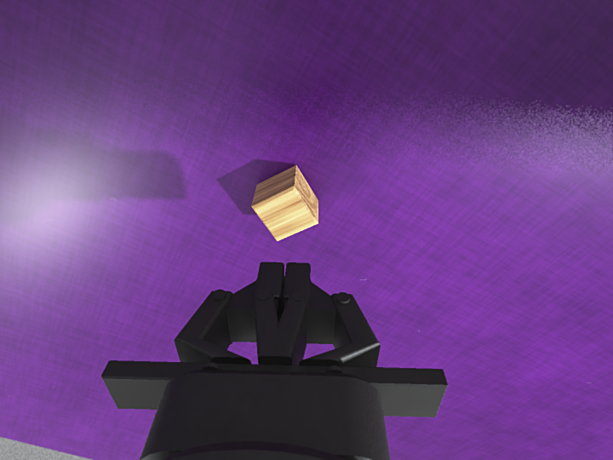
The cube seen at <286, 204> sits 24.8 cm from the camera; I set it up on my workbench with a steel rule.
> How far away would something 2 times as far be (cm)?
49.6 cm
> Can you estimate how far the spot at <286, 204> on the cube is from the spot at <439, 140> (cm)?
11 cm
